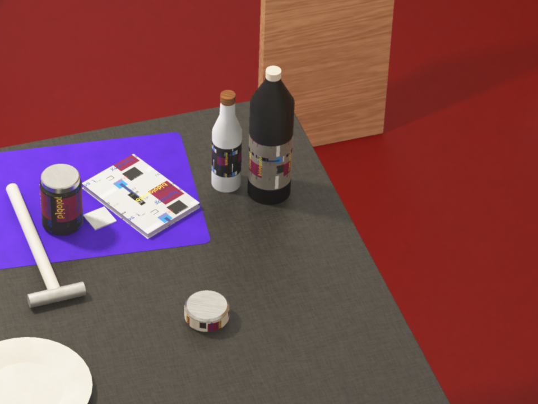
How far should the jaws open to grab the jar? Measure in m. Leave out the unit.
0.08
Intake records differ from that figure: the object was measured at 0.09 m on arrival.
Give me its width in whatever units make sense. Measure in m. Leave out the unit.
0.09
